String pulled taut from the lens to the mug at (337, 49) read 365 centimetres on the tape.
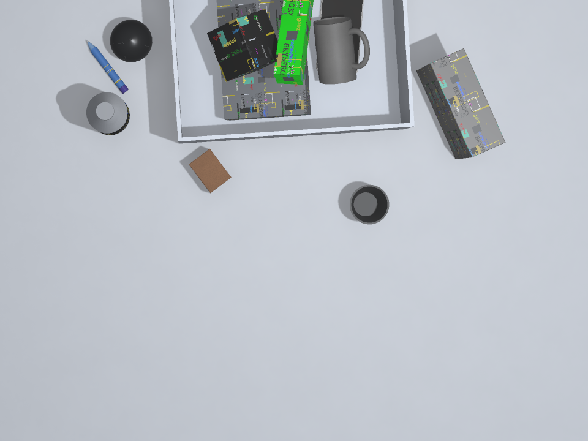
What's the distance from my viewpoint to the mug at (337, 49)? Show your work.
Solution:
Distance = 365.0 cm (your figure)
So the depth is 365.0 cm.
